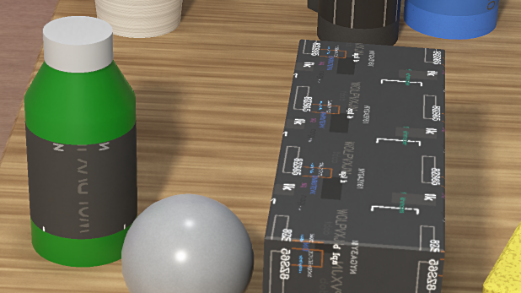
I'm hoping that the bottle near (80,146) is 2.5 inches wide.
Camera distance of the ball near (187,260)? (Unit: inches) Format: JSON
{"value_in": 27}

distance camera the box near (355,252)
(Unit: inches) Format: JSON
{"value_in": 23.8}

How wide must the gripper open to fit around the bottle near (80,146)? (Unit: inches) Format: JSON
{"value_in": 1.9}

